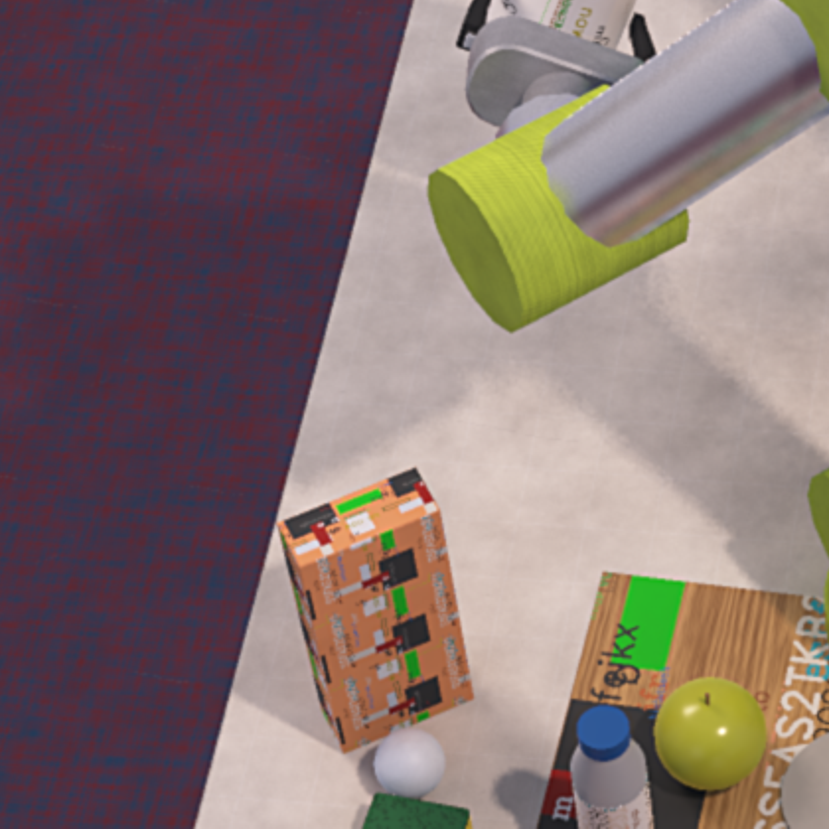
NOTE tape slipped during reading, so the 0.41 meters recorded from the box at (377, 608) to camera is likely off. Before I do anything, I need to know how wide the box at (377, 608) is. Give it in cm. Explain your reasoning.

Distance ≈ 208.4 cm
Opposite edges: (302, 629), (455, 592)
Apparent size = √((455 - 302)² + (629 - 592)²) = 157 px
Focal length ≈ 3520 px
Real size = distance × apparent size / focal length = 208.4 × 157 / 3520 = 9.3 cm
